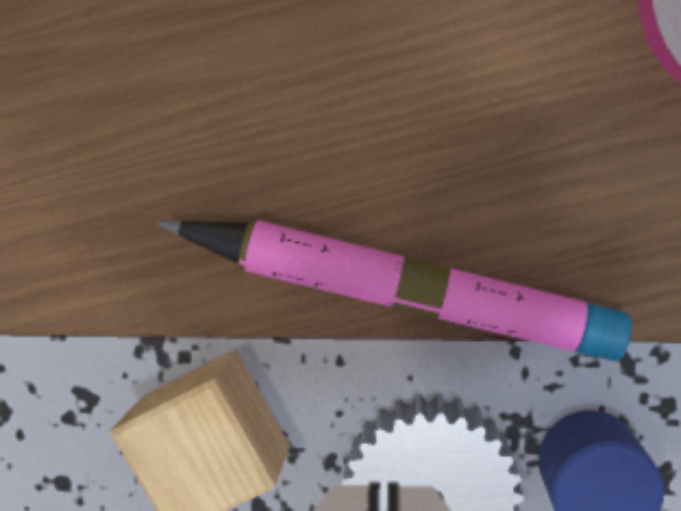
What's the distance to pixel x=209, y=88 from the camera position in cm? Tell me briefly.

The distance between the lens and pixel x=209, y=88 is 25.5 cm.

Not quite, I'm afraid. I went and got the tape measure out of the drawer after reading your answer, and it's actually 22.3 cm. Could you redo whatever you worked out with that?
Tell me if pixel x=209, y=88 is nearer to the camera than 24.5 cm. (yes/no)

Yes.

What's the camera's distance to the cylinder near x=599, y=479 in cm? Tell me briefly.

Measured from the camera, the cylinder near x=599, y=479 is 20.3 cm away.

